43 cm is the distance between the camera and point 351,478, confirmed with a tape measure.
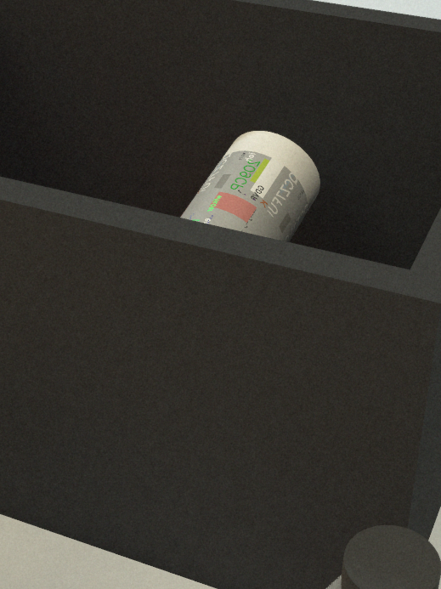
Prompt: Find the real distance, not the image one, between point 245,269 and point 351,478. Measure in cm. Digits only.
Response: 9.7

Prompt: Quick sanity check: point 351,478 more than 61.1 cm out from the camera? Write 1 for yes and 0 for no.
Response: 0

